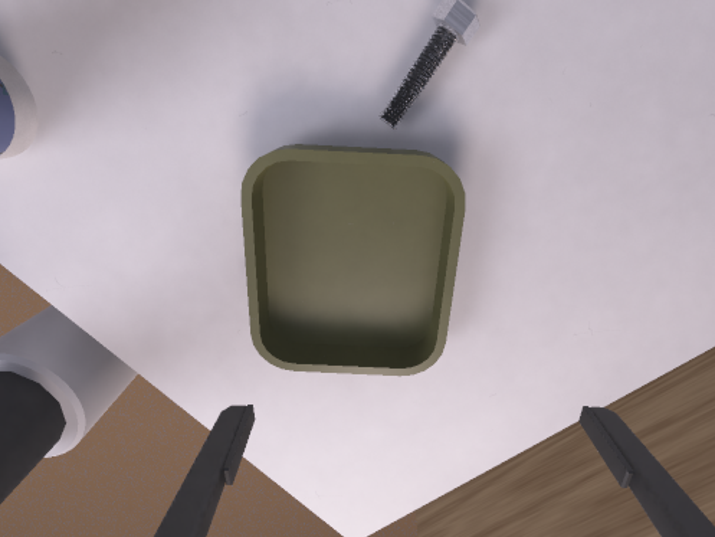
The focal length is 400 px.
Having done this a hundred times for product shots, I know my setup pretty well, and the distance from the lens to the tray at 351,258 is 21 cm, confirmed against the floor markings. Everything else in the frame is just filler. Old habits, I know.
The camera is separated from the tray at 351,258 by 21 cm.
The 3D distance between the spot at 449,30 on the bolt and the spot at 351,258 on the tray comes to 11.1 cm.
